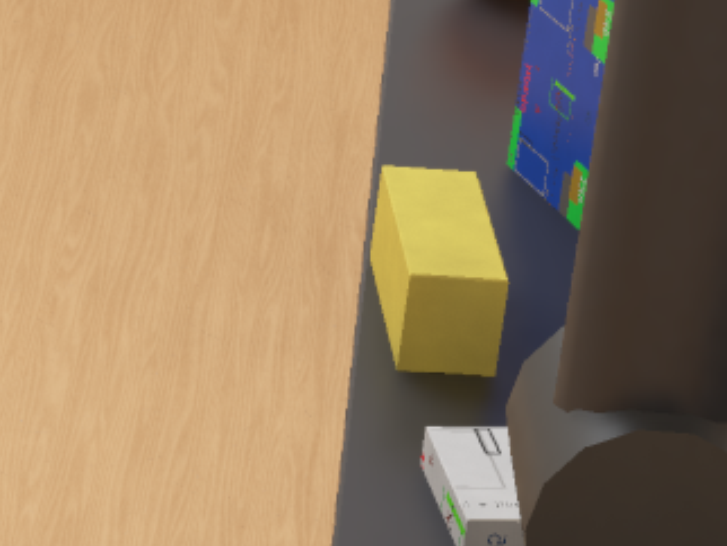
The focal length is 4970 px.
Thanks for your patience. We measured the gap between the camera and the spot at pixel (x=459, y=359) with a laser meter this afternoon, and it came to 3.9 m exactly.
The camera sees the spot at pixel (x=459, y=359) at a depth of 3.9 m.
